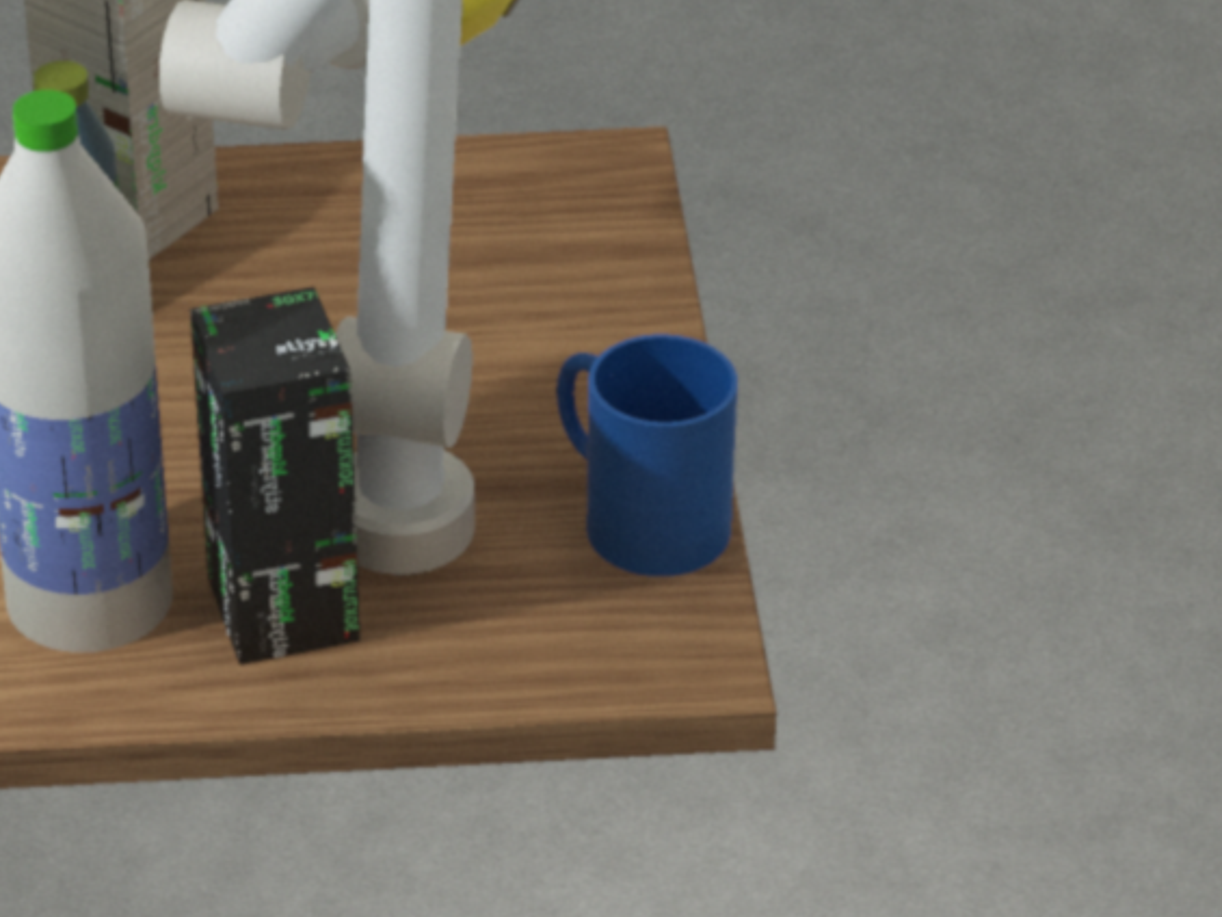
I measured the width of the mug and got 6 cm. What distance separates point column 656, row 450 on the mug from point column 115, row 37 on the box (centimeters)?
31 cm

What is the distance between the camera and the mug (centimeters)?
149 cm

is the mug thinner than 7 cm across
yes

